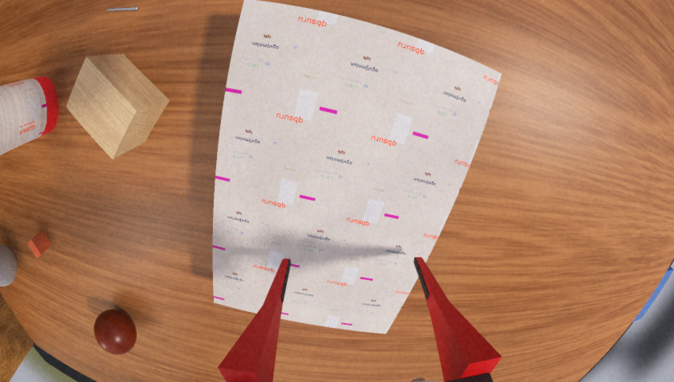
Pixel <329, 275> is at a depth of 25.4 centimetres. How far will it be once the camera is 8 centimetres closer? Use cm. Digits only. 17.4
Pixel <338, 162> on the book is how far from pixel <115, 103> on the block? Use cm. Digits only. 19.1
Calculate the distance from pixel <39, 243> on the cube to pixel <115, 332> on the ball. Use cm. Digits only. 20.1
